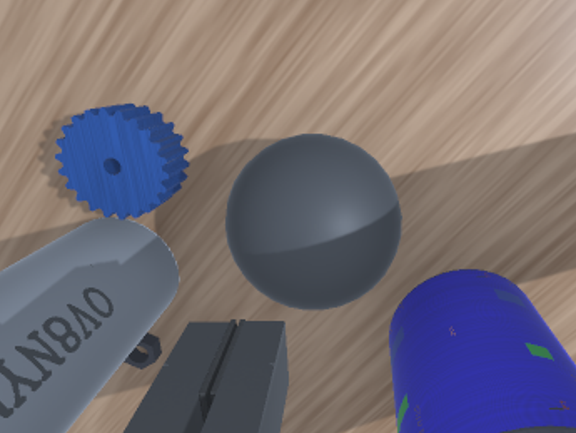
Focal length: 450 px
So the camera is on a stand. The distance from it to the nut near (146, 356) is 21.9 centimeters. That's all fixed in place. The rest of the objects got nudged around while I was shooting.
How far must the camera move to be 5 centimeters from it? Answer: 16.9 centimeters.
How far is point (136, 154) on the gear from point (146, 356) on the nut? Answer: 10.1 centimeters.
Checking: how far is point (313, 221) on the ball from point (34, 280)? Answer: 8.3 centimeters.
